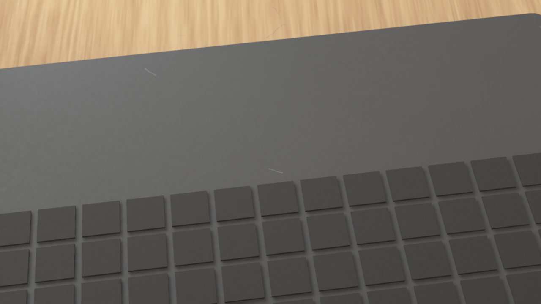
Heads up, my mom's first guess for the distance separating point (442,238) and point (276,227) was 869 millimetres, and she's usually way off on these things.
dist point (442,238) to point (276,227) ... 69 millimetres
